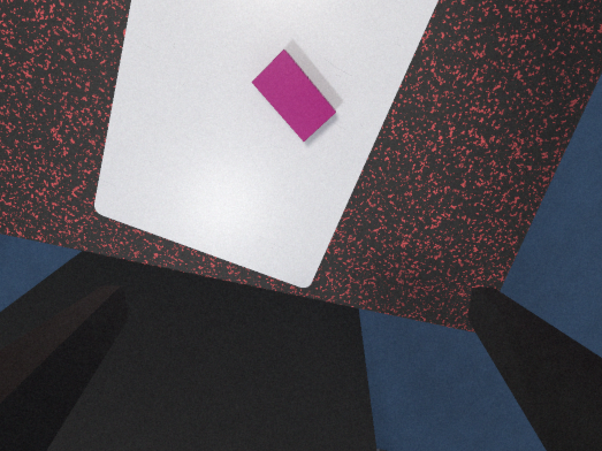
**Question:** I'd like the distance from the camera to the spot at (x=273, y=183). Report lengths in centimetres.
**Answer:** around 35.1 centimetres

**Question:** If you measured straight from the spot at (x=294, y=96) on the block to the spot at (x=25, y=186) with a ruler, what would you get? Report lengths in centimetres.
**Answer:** around 24.5 centimetres

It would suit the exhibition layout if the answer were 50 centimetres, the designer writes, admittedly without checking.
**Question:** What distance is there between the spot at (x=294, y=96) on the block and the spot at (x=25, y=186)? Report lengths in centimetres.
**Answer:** around 24.5 centimetres

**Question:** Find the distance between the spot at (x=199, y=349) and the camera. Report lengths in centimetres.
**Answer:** around 79.2 centimetres

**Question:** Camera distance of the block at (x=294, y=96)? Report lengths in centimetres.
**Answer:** around 30.9 centimetres

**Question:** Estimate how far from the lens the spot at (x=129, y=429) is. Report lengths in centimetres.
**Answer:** around 59.8 centimetres

